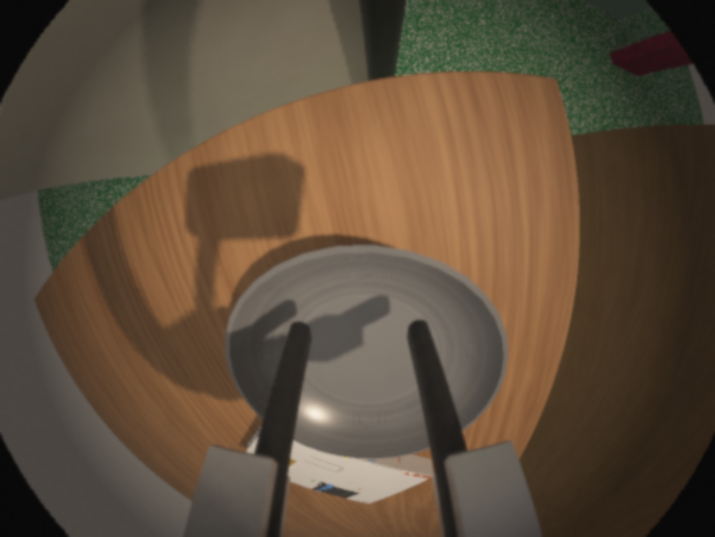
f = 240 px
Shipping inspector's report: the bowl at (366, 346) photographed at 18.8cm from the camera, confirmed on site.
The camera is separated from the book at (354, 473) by 22.9cm.
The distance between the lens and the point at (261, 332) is 17.1cm.
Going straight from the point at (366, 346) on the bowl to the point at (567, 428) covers 107.2cm.
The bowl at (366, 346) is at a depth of 18.8cm.
